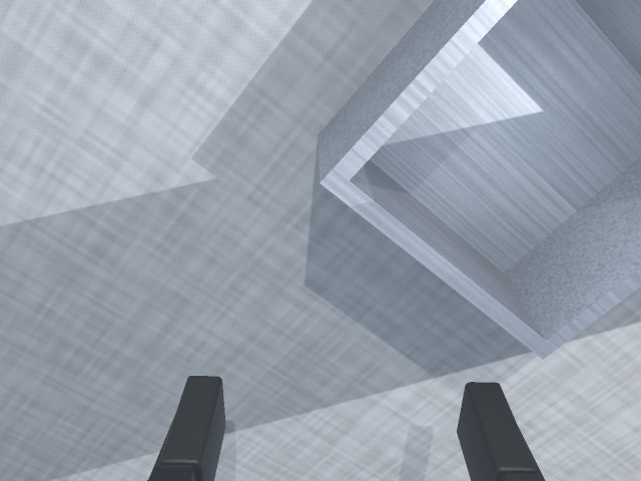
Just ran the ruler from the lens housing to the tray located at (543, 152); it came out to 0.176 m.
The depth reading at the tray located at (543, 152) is 0.176 m.
